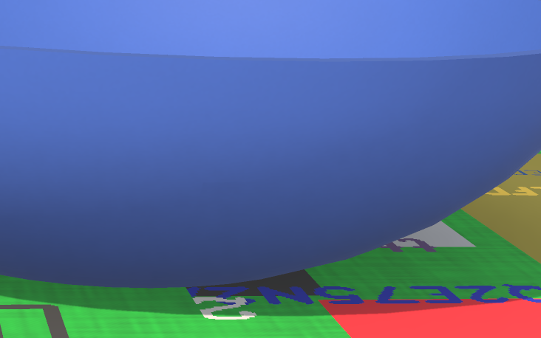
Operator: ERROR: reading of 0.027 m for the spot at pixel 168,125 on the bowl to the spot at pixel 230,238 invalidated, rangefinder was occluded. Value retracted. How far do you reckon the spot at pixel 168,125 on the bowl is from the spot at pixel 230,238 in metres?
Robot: About 0.03 m apart.
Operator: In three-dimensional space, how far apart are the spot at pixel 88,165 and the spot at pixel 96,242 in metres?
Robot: It's about 0.021 m.
